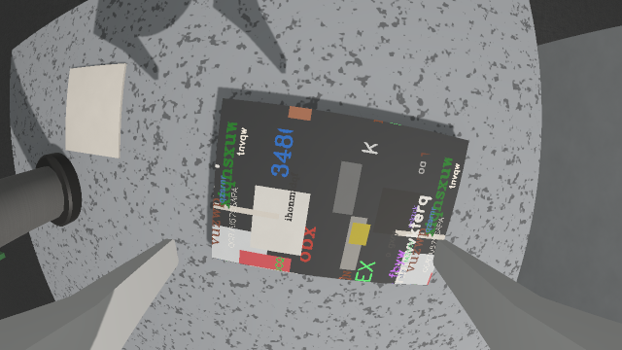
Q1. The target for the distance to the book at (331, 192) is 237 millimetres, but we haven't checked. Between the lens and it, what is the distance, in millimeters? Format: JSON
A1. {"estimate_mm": 211}

